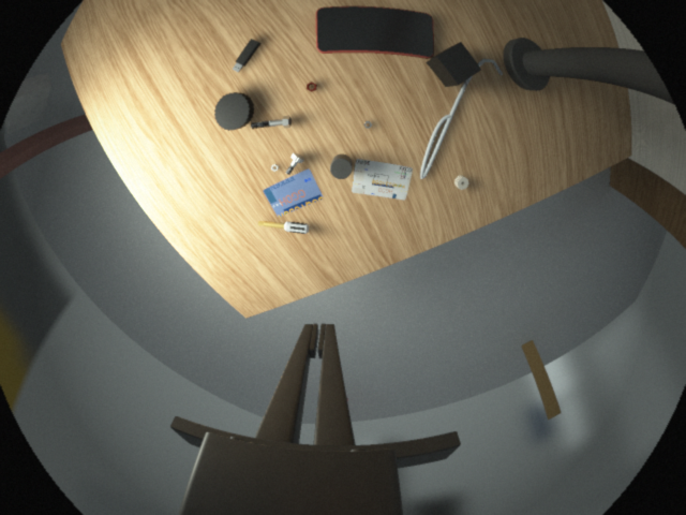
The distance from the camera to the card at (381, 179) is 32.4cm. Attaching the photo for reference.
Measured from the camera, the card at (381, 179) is 32.4cm away.
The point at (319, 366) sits 216.2cm from the camera.
